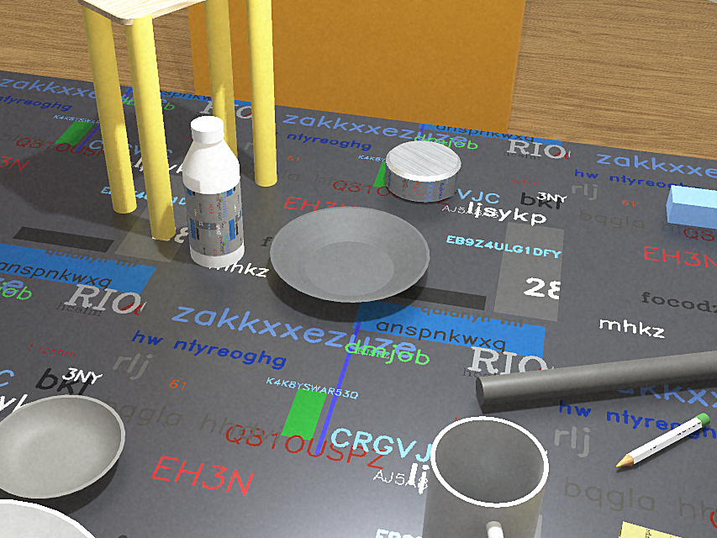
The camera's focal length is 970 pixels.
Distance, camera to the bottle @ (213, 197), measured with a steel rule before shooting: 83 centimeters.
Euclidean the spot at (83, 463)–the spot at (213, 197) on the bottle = 25.4 centimeters.
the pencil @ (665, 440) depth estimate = 71.3 centimeters.
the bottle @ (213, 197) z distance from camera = 83 centimeters.
